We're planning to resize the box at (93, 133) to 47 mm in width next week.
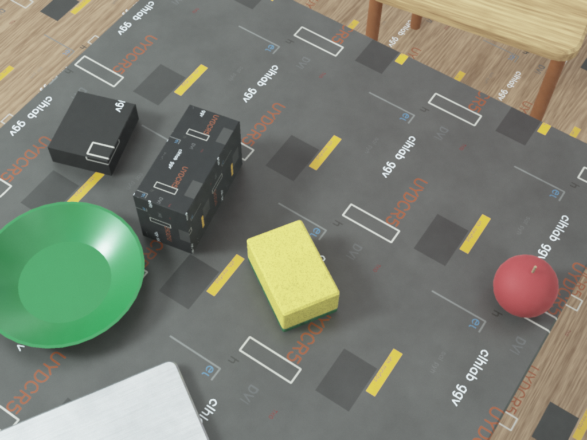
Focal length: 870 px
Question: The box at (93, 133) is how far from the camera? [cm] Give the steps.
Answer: Physical span ≈ 7.3 cm
Edges: (63, 118), (125, 147)
Span in the image = √((125 − 63)² + (147 − 118)²) = 68 px
Depth = focal length × physical span / span in the image = 870 × 7.3 / 68 = 93.4 cm
